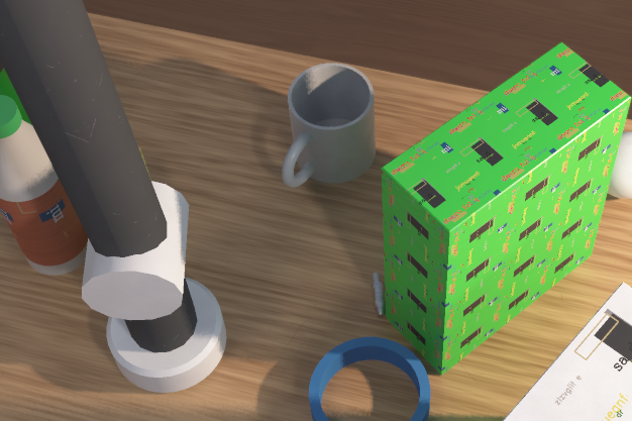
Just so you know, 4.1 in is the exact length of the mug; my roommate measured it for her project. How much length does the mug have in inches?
4.1 in
